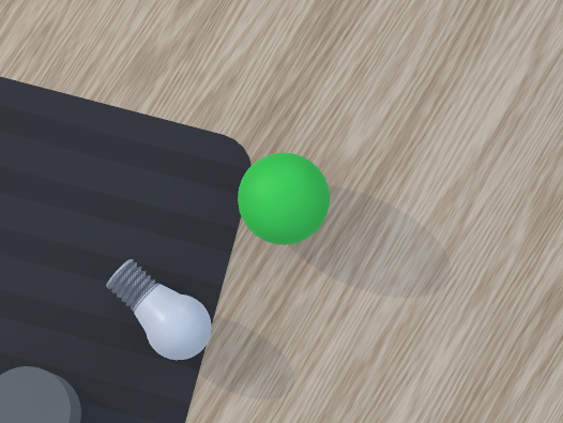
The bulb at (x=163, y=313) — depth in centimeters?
61.7
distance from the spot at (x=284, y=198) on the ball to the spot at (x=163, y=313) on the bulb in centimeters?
7
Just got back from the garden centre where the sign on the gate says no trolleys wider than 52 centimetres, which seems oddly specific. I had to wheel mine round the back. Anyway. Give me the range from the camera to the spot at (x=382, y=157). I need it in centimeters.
65.7
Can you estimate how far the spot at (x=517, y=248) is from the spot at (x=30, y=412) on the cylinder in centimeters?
22.4
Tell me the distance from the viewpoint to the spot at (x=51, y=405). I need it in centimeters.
59.9
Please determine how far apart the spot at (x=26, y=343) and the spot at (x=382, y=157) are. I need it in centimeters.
17.8
